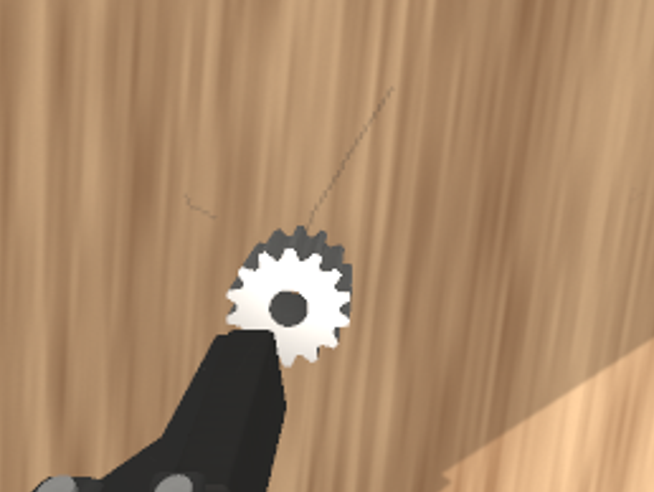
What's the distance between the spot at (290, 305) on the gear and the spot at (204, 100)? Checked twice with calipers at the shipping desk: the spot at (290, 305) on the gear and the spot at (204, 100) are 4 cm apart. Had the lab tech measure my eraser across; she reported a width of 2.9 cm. 4 cm
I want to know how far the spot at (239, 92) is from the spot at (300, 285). 3.7 cm
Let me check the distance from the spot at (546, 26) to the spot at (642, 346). 6.7 cm
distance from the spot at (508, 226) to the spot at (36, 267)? 8.7 cm
